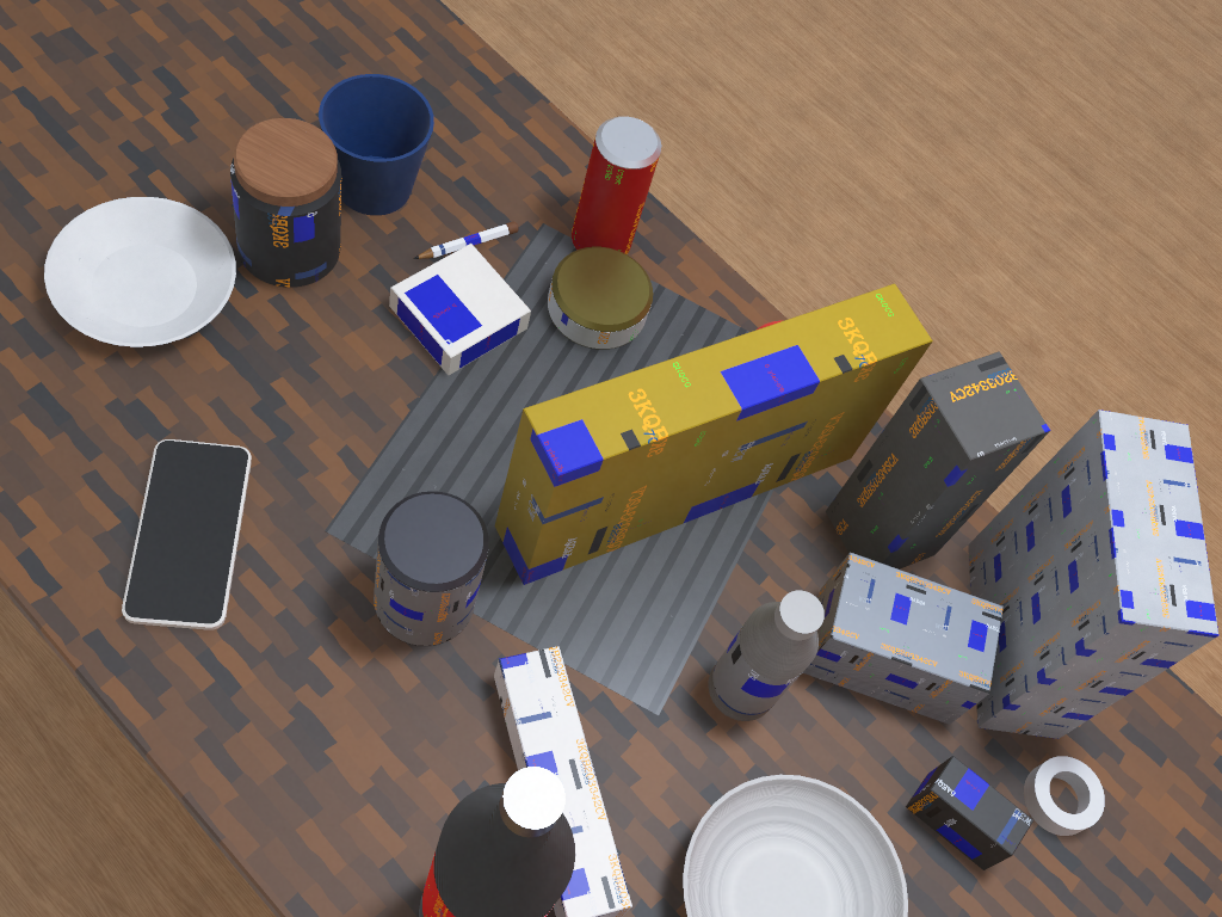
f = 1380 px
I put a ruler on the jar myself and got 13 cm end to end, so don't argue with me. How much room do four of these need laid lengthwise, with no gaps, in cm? 52
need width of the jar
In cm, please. 7.7
